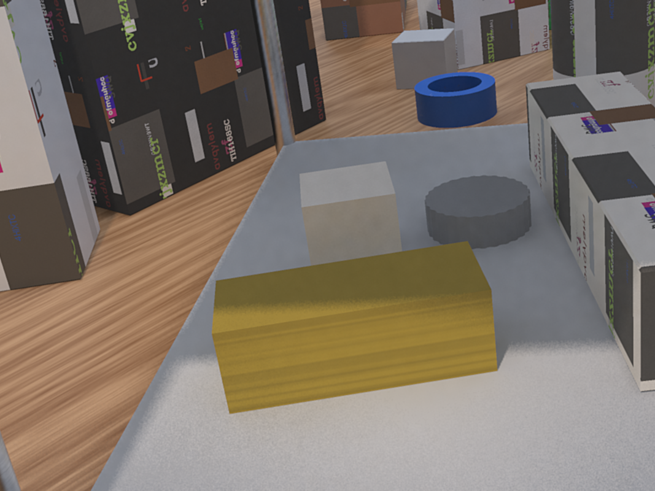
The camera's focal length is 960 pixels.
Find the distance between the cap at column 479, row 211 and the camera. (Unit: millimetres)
369
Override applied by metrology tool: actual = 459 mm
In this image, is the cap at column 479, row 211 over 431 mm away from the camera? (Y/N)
Y
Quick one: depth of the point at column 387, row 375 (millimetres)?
362
